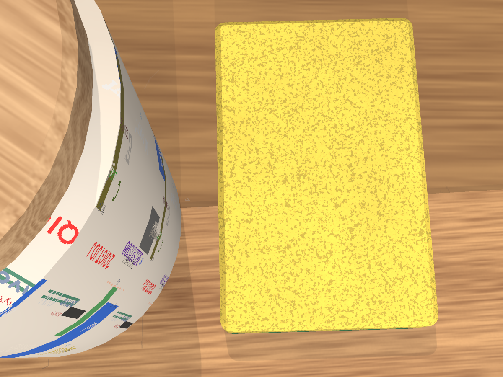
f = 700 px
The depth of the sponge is 229 mm.
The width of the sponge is 68 mm.
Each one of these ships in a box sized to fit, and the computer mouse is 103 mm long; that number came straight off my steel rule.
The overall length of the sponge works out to 105 mm.
